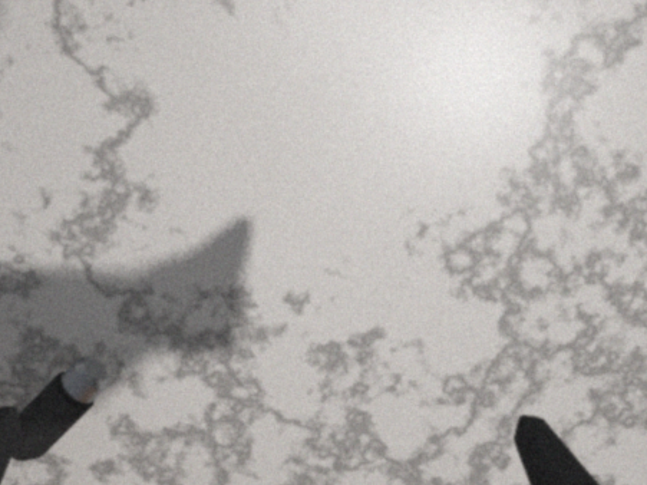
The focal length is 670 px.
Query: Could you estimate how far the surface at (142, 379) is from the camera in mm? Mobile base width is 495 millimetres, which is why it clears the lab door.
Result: 295 millimetres
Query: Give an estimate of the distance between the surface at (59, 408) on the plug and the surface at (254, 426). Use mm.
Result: 86 millimetres
